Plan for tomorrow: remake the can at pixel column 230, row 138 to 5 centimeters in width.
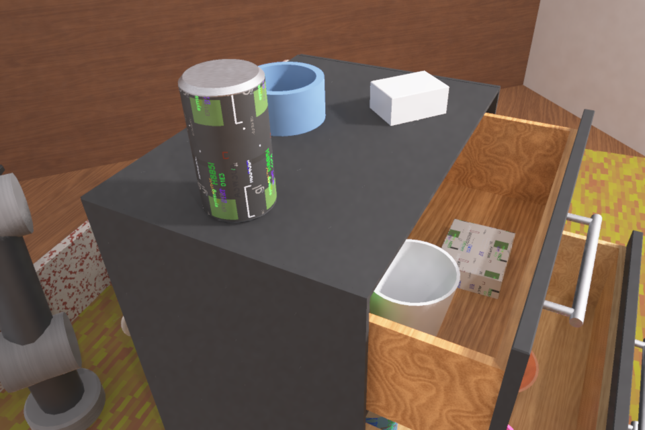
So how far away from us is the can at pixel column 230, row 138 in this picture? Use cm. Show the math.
True span ≈ 6.4 cm
Opposite edges: (190, 148), (270, 132)
Span in the image = √((270 - 190)² + (148 - 132)²) = 82 px
Focal length ≈ 530 px
Distance from the camera = focal length × true span / span in the image = 530 × 6.4 / 82 = 41.4 cm
